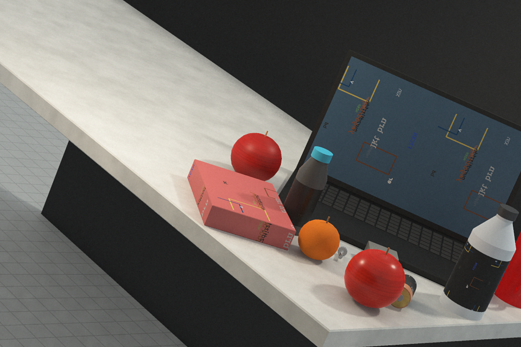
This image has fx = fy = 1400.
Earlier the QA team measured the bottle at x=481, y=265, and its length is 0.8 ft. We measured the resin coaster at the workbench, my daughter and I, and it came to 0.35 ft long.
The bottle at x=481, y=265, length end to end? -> It's 0.8 ft long.
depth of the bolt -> That's 9.4 ft.
